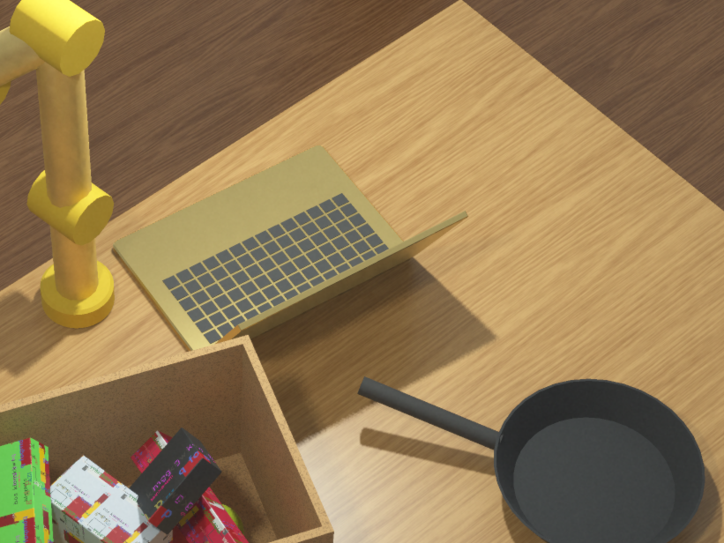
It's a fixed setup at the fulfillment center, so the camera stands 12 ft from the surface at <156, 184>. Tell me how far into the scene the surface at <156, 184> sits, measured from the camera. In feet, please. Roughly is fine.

12 ft

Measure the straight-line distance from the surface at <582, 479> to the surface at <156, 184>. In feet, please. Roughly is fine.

approx. 4 ft

